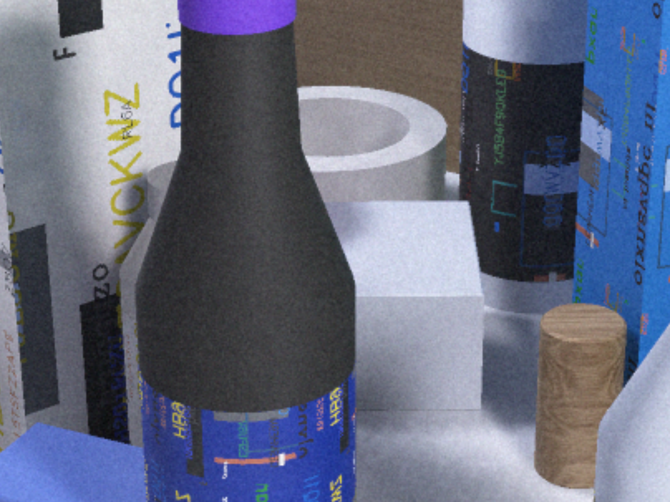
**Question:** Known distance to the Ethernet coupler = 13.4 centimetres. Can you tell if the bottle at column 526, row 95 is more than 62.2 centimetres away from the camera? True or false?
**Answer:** true

